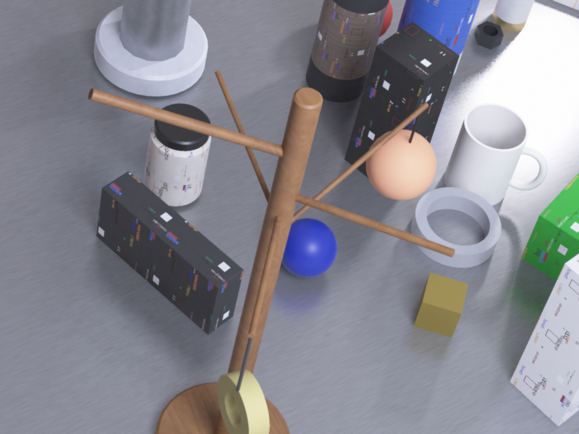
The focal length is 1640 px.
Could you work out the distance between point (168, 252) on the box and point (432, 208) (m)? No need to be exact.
0.4 m

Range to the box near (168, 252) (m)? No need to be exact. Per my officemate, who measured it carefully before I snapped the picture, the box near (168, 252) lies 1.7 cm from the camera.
It looks closer to 1.7 m, so I'd double-check that 1.7 cm.

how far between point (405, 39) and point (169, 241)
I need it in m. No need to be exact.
0.4 m

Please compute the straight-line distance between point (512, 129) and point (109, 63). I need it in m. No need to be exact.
0.5 m

